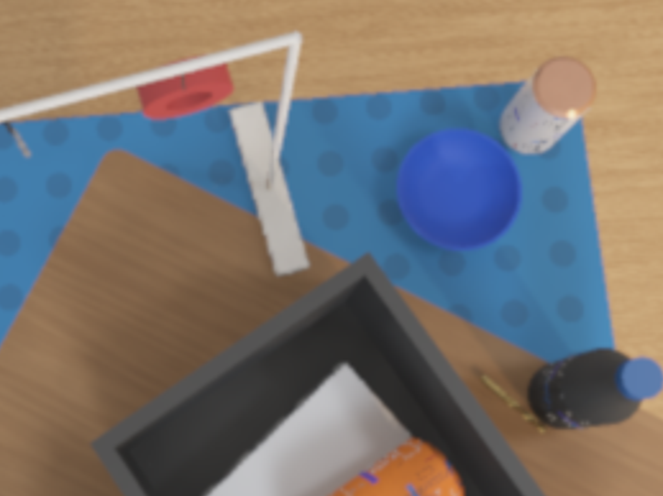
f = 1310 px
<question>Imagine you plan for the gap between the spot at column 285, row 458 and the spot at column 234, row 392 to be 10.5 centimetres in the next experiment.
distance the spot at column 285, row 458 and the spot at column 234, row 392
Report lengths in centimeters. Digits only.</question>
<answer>10.2</answer>
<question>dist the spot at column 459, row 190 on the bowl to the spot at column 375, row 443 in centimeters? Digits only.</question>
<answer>25.3</answer>
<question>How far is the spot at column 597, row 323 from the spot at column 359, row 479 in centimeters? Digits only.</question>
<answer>29</answer>
